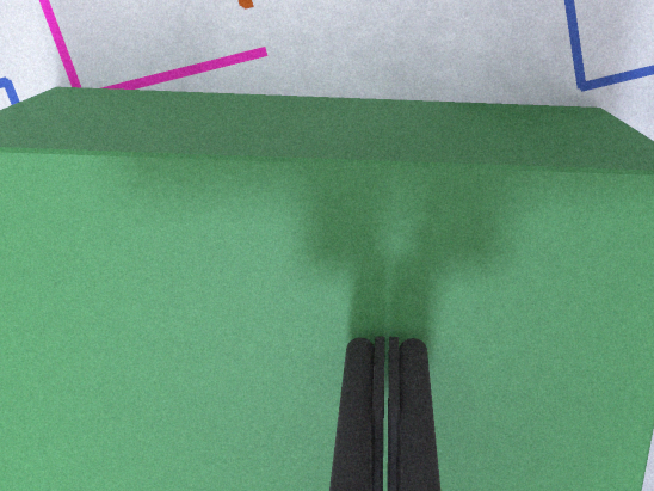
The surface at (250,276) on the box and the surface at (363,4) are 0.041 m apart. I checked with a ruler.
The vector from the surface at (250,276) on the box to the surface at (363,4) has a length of 0.041 m.
